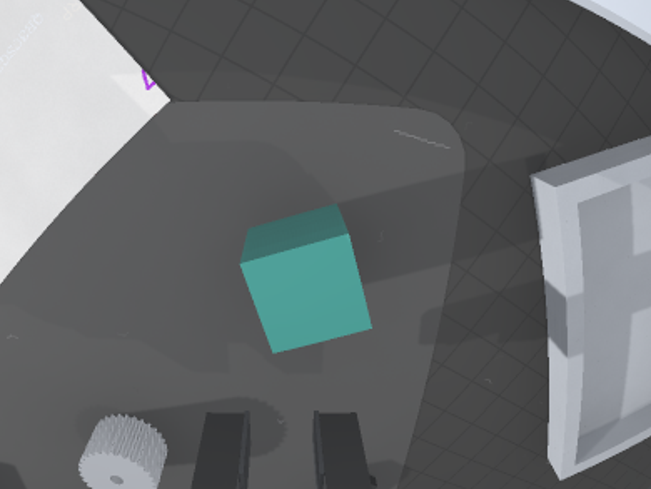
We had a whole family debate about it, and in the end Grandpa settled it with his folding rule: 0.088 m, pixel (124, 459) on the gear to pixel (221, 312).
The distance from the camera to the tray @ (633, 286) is 0.2 m.
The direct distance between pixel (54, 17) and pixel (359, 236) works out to 0.152 m.
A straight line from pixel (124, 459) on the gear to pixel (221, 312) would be 0.088 m long.
